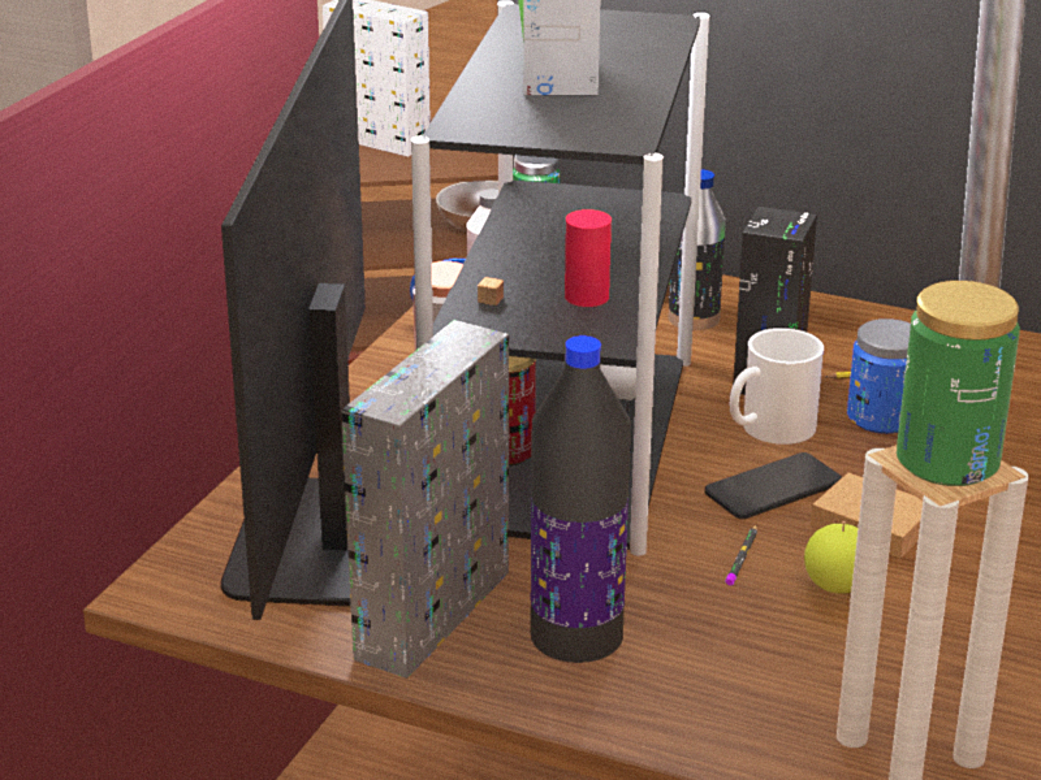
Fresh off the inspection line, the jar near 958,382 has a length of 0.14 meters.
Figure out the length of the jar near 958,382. 0.14 meters.
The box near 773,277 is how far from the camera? 1.91 meters.
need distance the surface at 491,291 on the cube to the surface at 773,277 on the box 0.33 meters.
